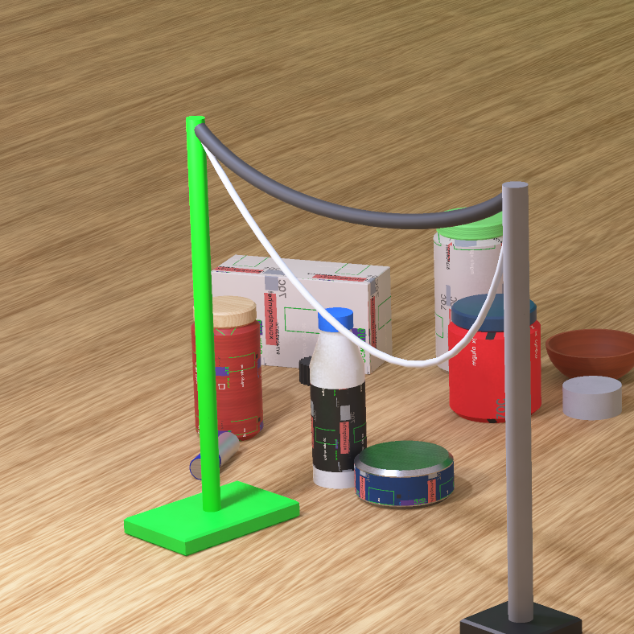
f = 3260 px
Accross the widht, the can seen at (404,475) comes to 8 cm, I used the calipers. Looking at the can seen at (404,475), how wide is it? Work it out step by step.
True span = 8.0 cm, as given
So the width is 8.0 cm.
